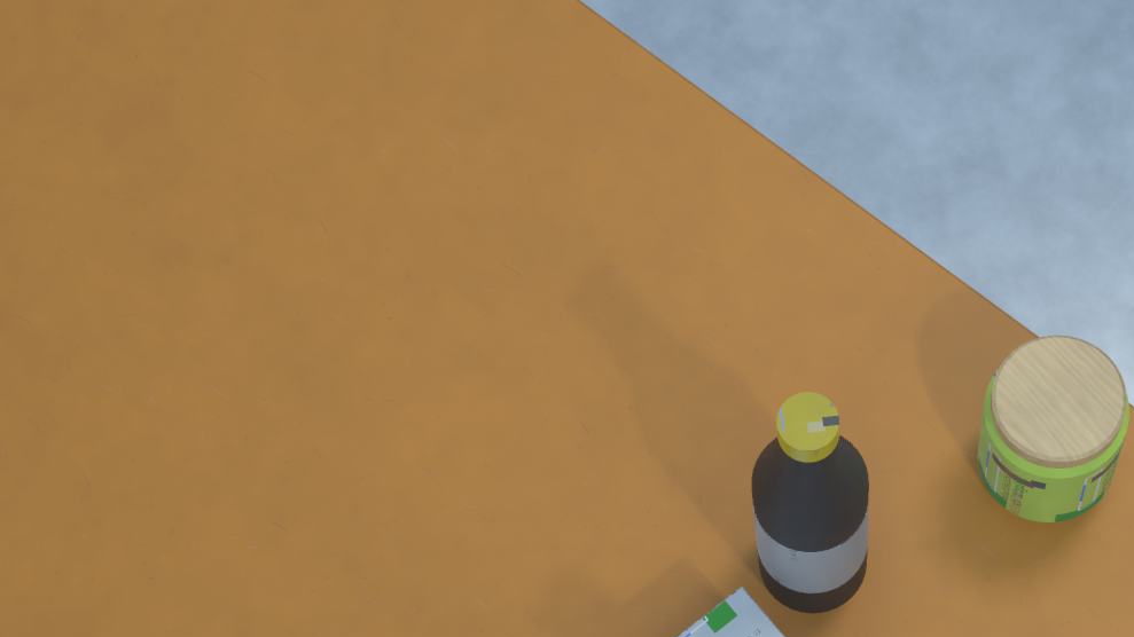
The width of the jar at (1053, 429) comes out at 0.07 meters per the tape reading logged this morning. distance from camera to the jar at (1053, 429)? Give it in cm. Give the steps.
True size = 7.0 cm, as given
Edges: (982, 411), (1121, 446)
Apparent size = sqrt((1121 - 982)^2 + (446 - 411)^2) = 143 px
Focal length: about 2840 px
Distance = focal length * true size / apparent size = 2840 * 7.0 / 143 = 139.0 cm
